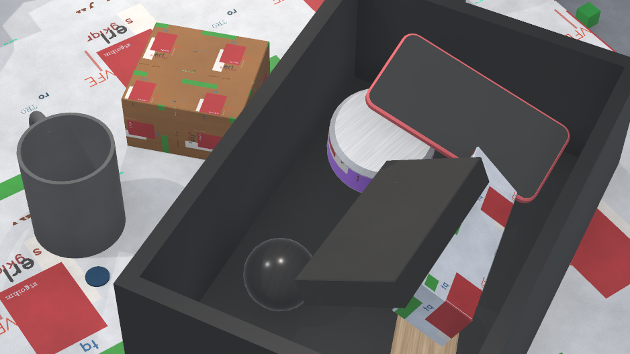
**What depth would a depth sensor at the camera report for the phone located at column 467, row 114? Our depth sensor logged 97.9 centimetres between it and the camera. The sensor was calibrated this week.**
97.9 centimetres.

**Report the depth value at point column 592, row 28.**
212.2 centimetres.

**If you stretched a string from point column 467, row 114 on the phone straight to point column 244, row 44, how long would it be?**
20.5 centimetres.

